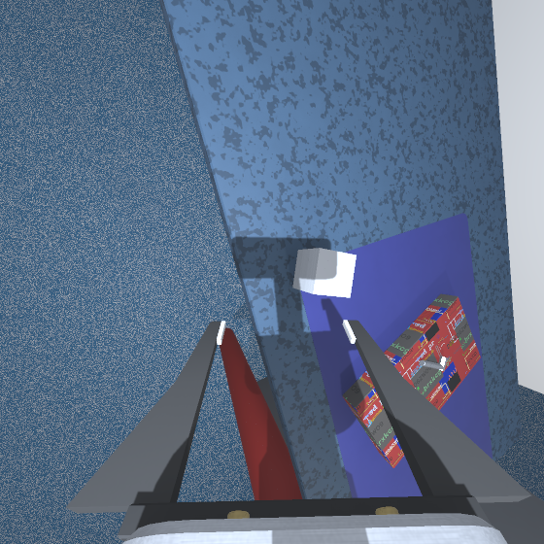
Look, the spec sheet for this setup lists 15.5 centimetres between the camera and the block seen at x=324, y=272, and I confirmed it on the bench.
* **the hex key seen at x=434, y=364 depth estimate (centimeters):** 22.4
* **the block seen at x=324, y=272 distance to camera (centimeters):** 15.5
